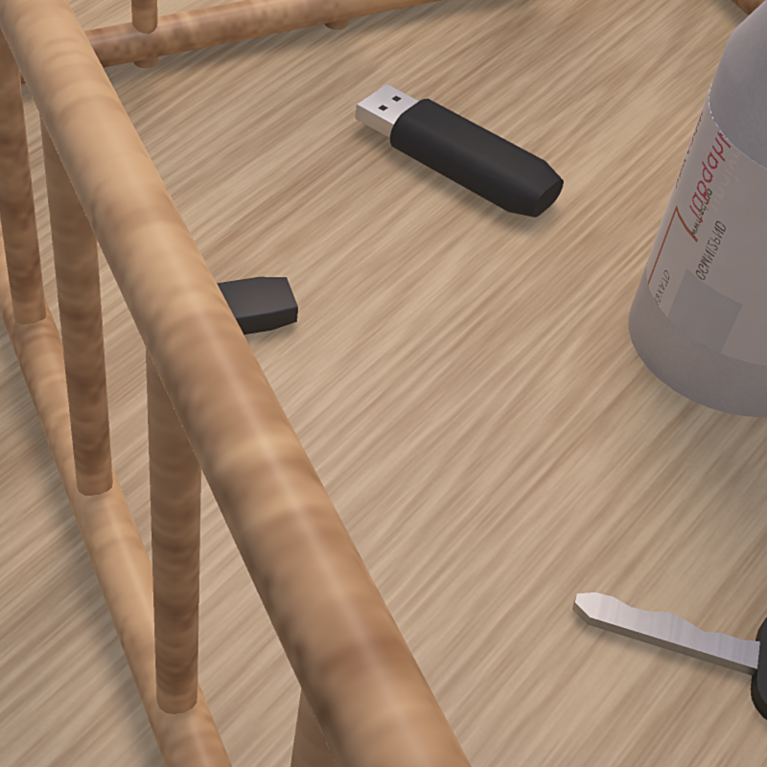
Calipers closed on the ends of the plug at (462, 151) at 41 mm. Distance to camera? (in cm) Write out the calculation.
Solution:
True span ≈ 4.1 cm (from the question)
Opposite edges: (364, 99), (555, 201)
Apparent span = sqrt((555 - 364)^2 + (201 - 99)^2) = 217 px
Focal length ≈ 1310 px
Depth = focal length * true span / apparent span = 1310 * 4.1 / 217 = 24.8 cm
